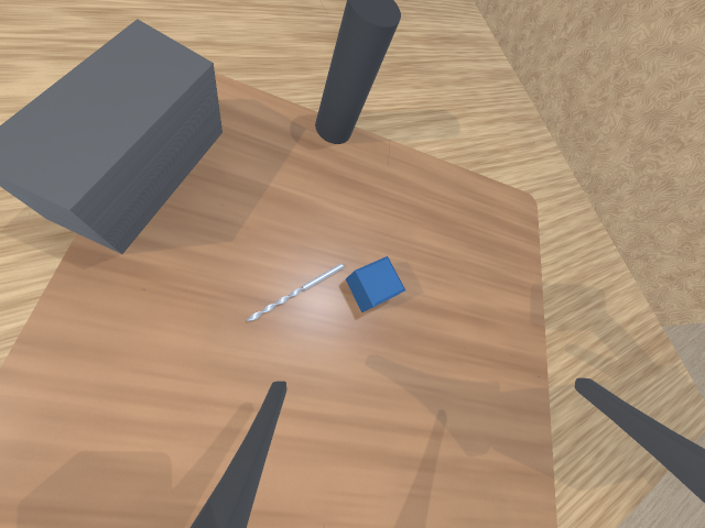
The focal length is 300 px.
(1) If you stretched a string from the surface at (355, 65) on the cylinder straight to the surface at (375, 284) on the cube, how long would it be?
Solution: 0.108 metres.
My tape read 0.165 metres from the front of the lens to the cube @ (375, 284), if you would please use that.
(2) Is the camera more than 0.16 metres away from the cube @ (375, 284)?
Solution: Yes.
